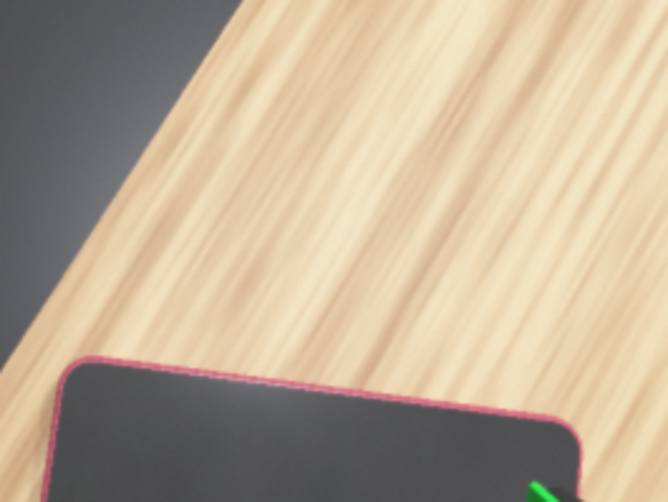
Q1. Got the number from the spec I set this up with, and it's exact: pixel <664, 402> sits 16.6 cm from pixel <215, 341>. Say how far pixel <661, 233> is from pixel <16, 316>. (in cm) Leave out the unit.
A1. 24.3

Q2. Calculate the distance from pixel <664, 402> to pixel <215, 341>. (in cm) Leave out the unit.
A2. 16.6

